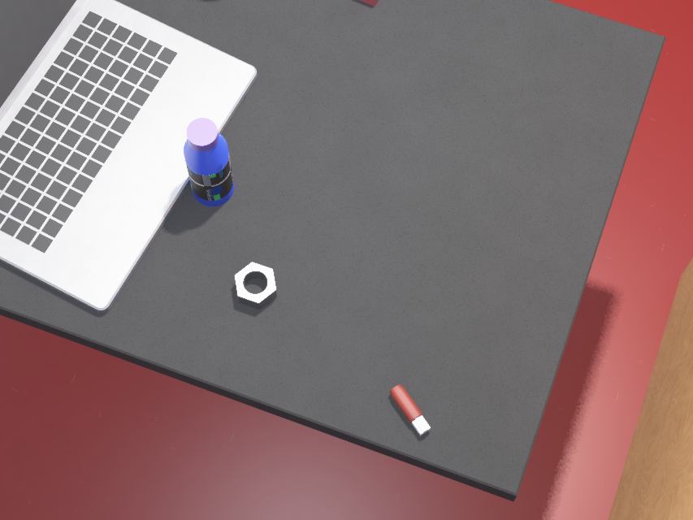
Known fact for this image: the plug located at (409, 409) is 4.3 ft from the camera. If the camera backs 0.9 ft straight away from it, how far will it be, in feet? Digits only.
5.2

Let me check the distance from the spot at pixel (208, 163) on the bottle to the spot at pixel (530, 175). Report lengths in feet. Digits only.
1.1

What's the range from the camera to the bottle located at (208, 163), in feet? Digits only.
4.3

